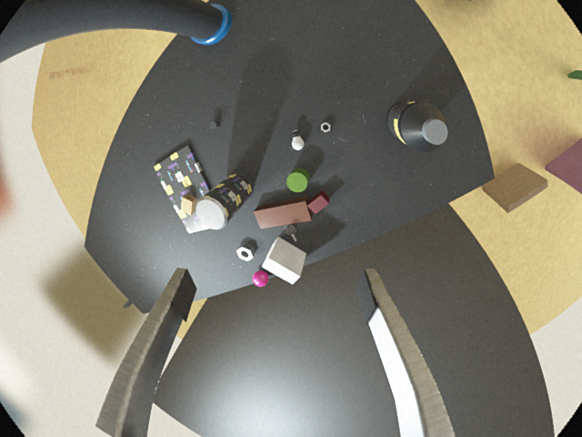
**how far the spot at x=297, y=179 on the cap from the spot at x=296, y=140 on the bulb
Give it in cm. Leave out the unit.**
7.1

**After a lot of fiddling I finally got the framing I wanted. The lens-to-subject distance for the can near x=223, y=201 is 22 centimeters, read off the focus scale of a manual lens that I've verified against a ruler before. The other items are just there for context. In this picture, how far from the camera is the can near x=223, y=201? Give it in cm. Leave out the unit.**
22

